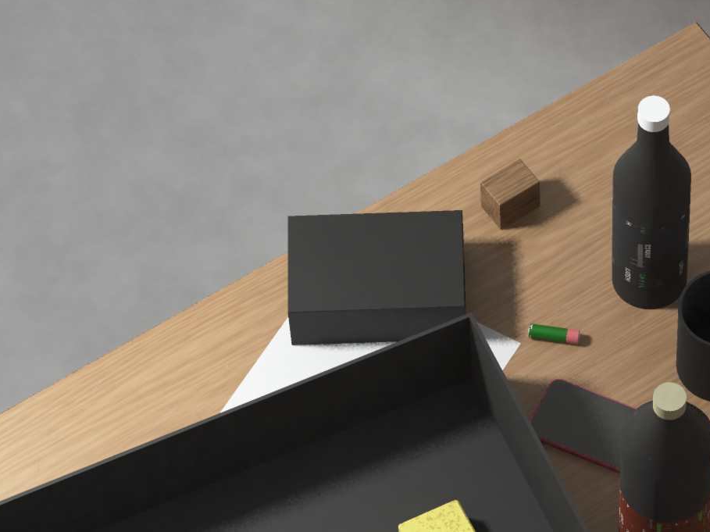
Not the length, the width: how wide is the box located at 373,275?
0.17 metres.
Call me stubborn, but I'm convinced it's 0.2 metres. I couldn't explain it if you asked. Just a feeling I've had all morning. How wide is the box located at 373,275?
0.17 metres.
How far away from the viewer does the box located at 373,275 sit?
3.96 metres.
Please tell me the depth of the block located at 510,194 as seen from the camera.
4.03 metres.
